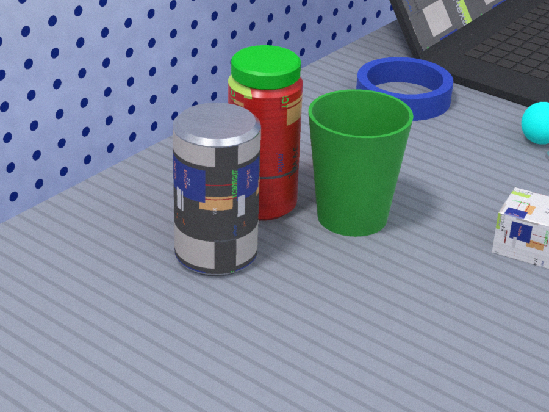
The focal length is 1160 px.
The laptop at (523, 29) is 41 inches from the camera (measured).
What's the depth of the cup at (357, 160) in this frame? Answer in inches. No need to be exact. About 29 inches.
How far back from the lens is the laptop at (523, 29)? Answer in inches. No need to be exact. 41 inches.
